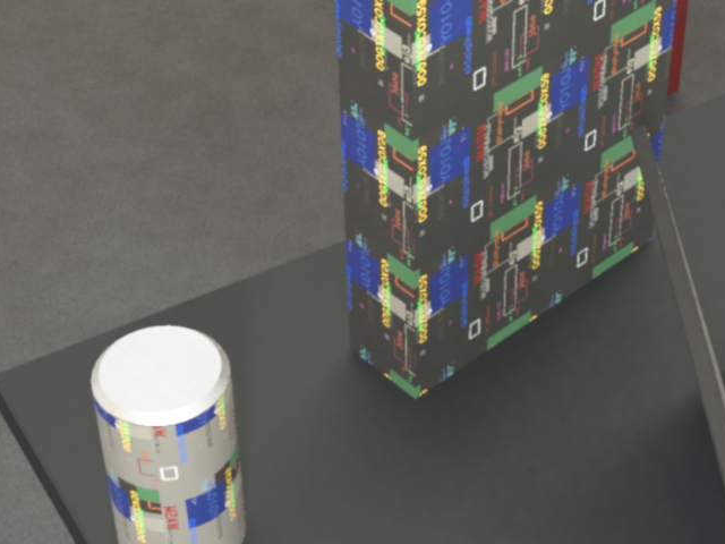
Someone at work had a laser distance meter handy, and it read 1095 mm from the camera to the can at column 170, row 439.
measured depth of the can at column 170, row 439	1095 mm
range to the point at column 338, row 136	3305 mm
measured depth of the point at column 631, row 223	1373 mm
